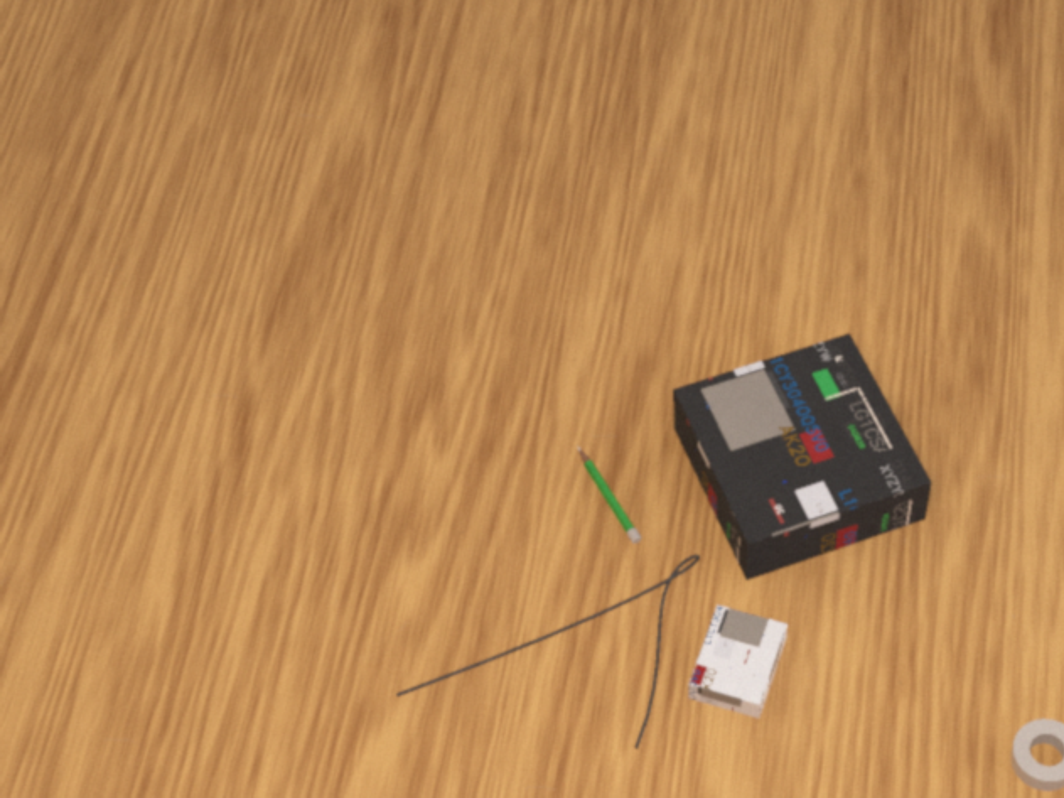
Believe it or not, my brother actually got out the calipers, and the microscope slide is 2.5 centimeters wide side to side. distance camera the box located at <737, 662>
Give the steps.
Actual span ≈ 6.7 cm
Edges: (702, 649), (772, 672)
Span in pixels = √((772 − 702)² + (672 − 649)²) = 74 px
Focal length ≈ 2190 px
Depth = focal length × actual span / span in pixels = 2190 × 6.7 / 74 = 198.3 cm
